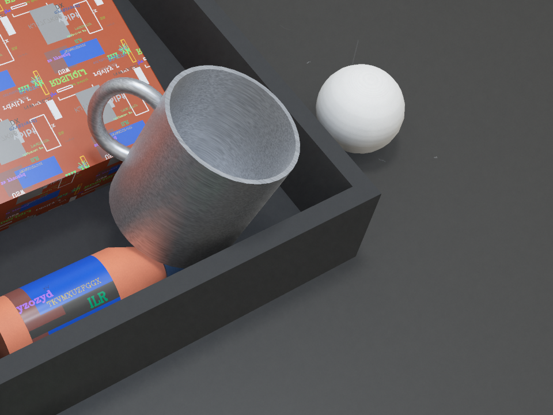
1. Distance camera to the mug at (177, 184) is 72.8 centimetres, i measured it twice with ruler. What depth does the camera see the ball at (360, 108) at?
around 89.6 centimetres
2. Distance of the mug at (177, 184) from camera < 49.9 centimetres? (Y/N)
N
